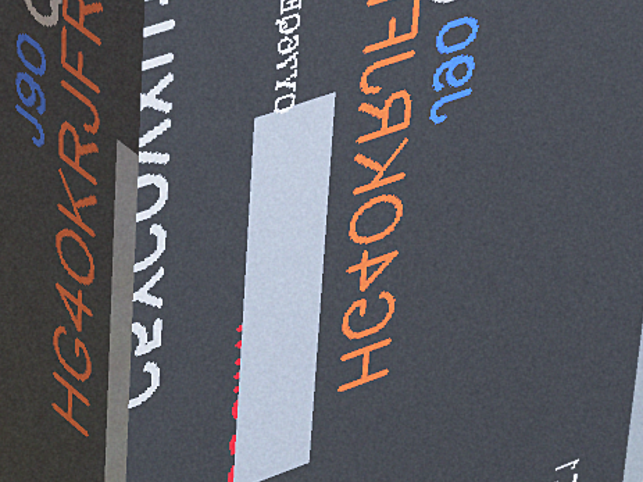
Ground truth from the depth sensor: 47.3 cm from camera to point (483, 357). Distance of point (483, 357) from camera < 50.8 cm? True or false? true
